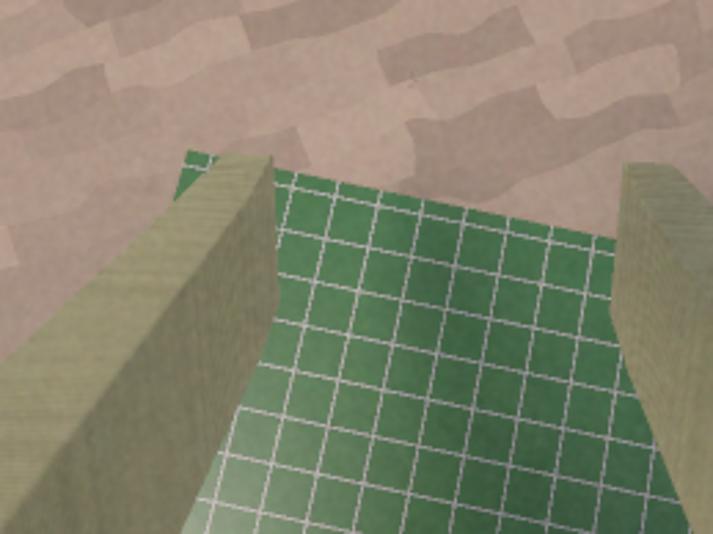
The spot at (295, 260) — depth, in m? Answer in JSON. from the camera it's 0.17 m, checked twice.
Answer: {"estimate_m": 0.17}
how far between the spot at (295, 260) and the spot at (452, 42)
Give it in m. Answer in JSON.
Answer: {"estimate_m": 0.049}
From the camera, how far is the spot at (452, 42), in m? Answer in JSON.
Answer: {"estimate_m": 0.176}
